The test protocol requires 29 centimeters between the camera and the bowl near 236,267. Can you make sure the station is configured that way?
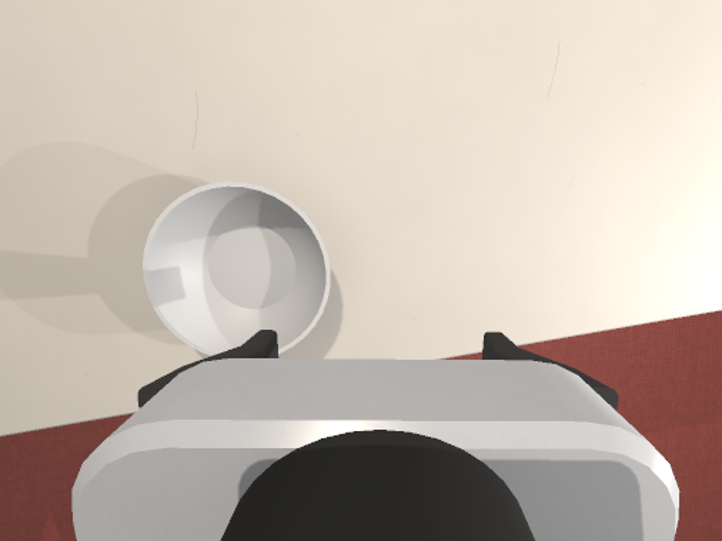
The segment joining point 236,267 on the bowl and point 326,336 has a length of 8 centimeters.
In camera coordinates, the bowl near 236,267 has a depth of 27 centimeters.
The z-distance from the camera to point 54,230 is 27 centimeters.
